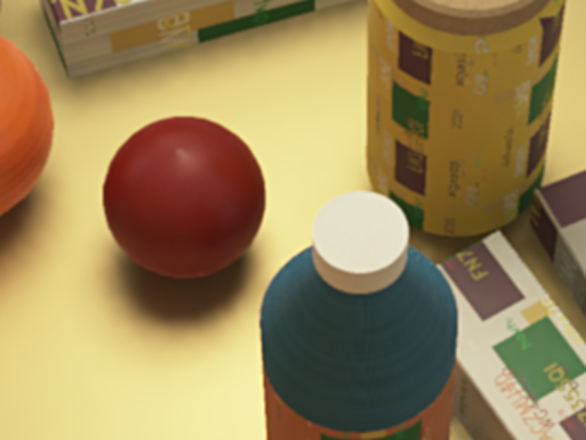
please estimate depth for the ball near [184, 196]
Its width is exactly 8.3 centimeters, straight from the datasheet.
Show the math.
True size ≈ 8.3 cm (your figure)
Edges: (103, 196), (264, 196)
Size in the image = 264 - 103 = 161 px
Focal length ≈ 2400 px
Depth = focal length * true size / size in the image = 2400 * 8.3 / 161 = 123.7 cm
